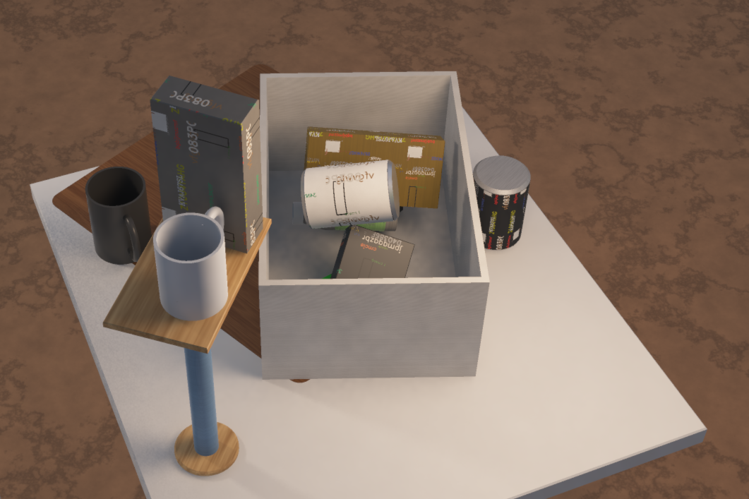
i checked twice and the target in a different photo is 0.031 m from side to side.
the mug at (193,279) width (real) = 0.06 m
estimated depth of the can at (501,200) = 1.67 m
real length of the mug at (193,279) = 0.1 m
